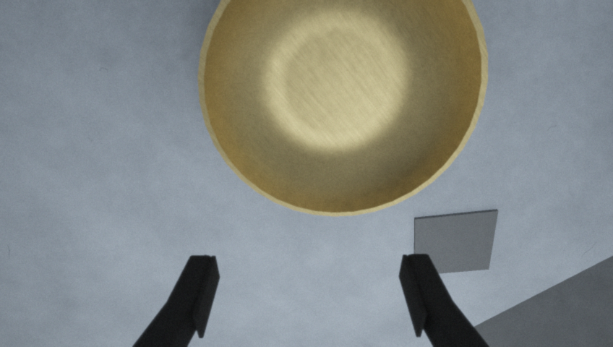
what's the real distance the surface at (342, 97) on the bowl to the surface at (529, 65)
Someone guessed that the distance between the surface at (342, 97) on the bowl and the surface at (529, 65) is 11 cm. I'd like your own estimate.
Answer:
10.8 cm.
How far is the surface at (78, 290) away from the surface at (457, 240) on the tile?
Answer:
32.3 cm.
